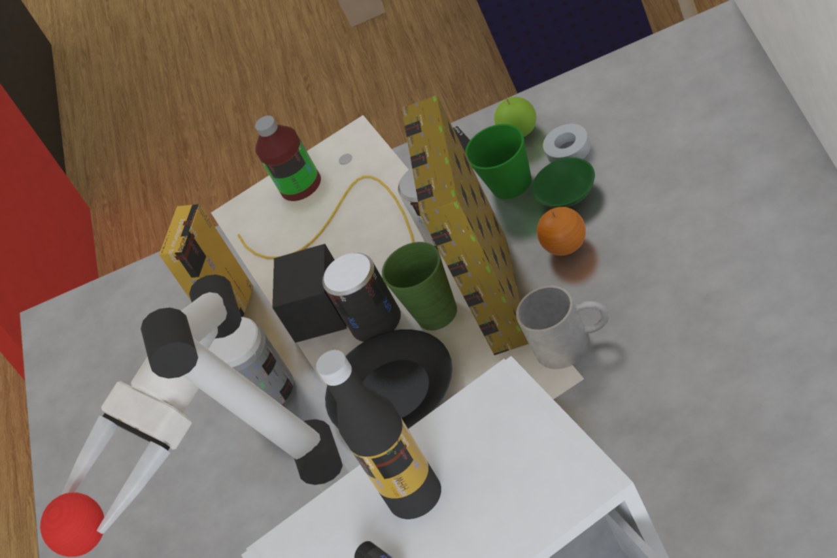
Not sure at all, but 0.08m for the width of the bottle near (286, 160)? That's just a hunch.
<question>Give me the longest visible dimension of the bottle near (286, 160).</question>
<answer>Roughly 0.14m</answer>
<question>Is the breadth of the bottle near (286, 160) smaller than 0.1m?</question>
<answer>Yes</answer>
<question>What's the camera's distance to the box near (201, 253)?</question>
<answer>Roughly 2.47m</answer>
